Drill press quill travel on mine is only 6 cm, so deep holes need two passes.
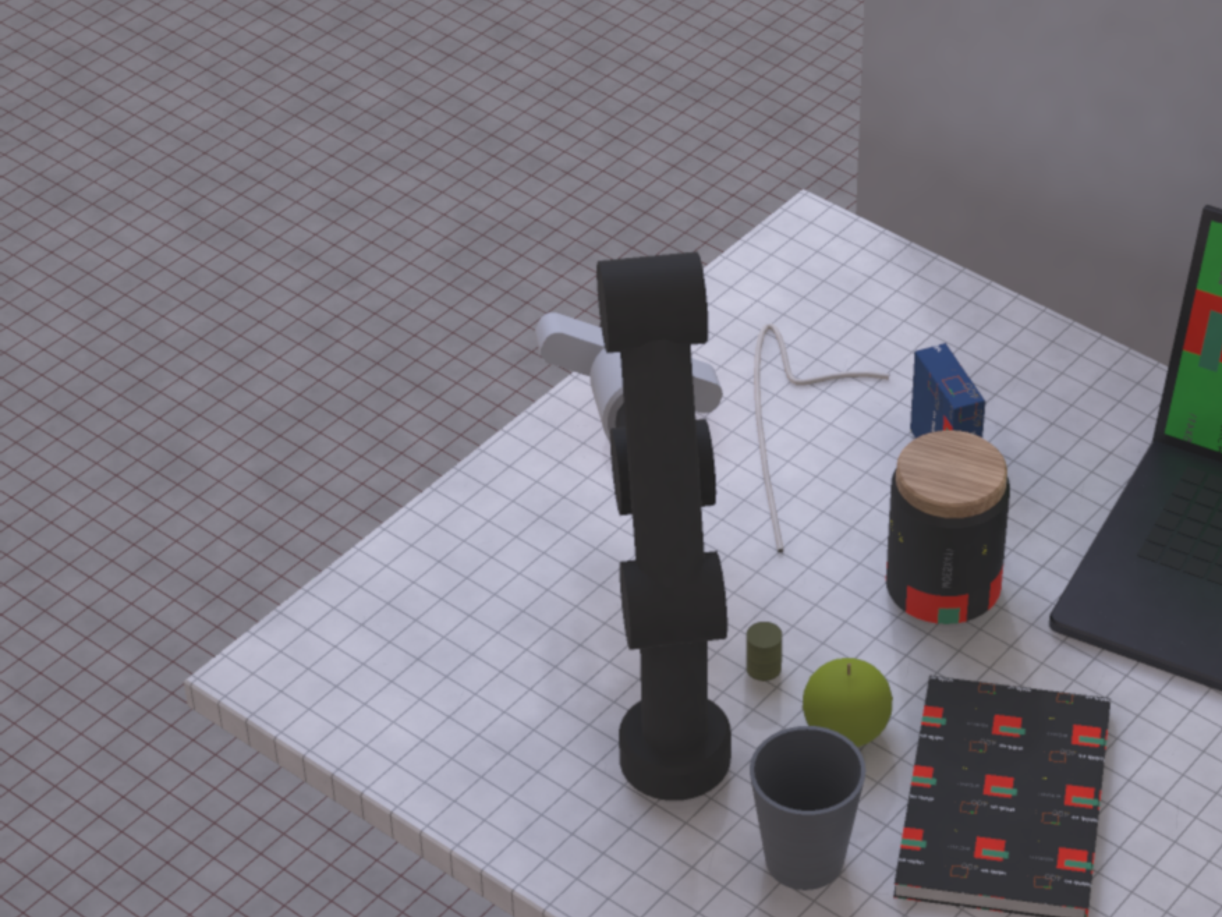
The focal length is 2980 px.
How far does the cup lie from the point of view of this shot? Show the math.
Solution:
Physical size ≈ 6.8 cm
Edges: (755, 808), (857, 808)
Apparent size = 857 − 755 = 102 px
Depth = focal length × physical size ÷ apparent size = 2980 × 6.8 ÷ 102 = 198.7 cm
